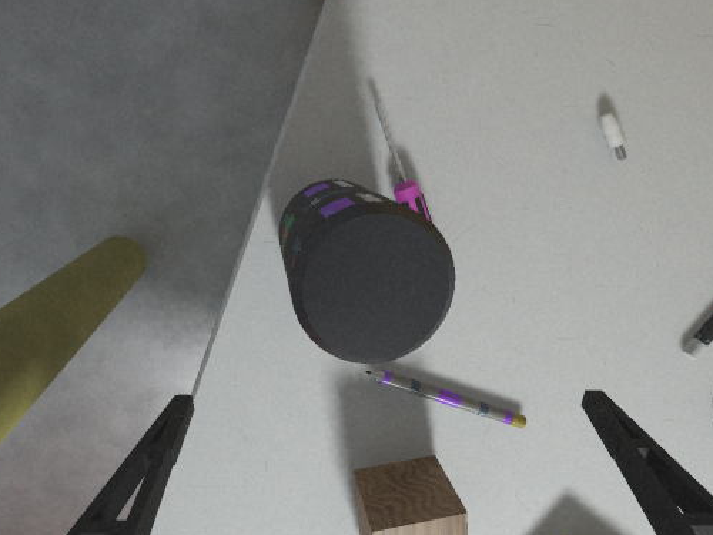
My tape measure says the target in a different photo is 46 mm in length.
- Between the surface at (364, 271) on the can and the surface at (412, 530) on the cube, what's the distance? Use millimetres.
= 190
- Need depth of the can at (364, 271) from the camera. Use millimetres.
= 197
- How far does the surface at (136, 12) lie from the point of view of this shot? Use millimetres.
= 823
